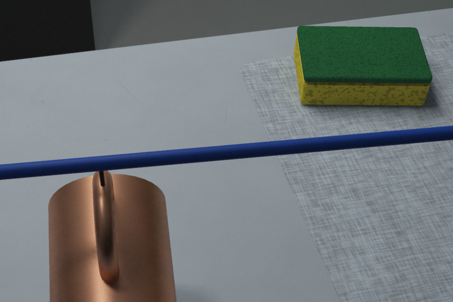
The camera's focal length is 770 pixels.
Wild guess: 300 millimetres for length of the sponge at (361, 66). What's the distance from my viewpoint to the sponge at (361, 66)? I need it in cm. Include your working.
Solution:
Actual size ≈ 11.0 cm
Edges: (295, 65), (428, 66)
Apparent size = sqrt((428 - 295)^2 + (66 - 65)^2) = 133 px
Depth = focal length * actual size / apparent size = 770 * 11.0 / 133 = 63.7 cm
